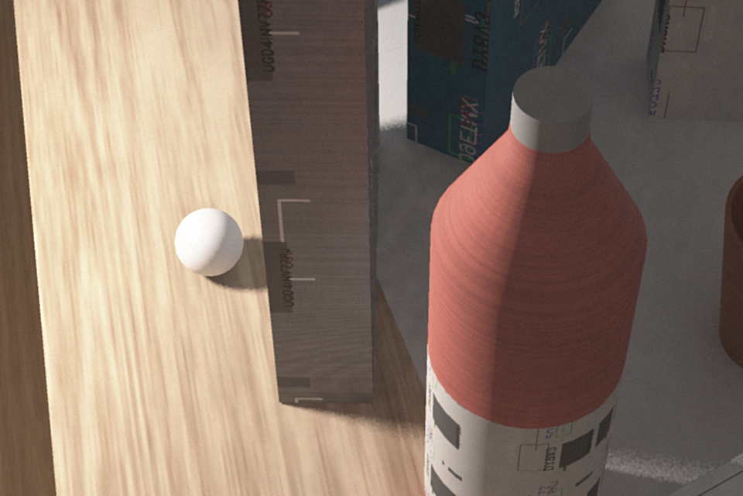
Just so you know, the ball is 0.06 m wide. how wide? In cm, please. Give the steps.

Physical size ≈ 6.0 cm (given)
So the width is 6.0 cm.
